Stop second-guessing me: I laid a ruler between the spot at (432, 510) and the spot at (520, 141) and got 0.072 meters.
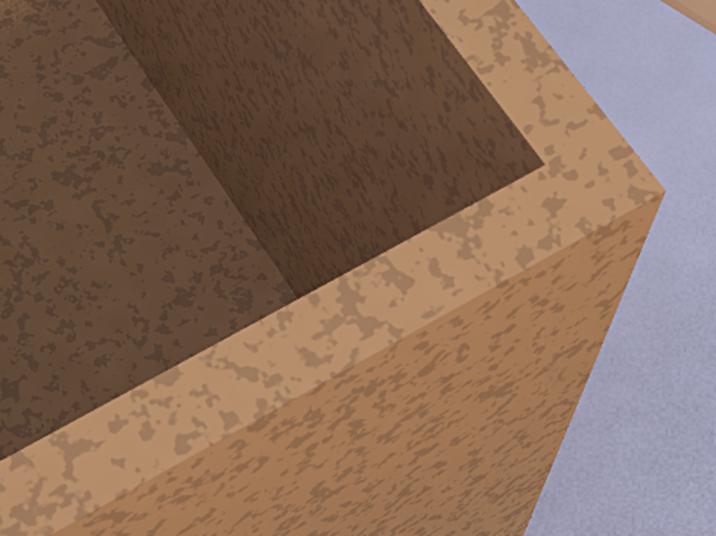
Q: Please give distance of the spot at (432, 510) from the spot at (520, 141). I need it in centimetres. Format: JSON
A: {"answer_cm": 7.2}
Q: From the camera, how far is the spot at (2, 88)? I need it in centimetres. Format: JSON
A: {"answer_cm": 33.6}
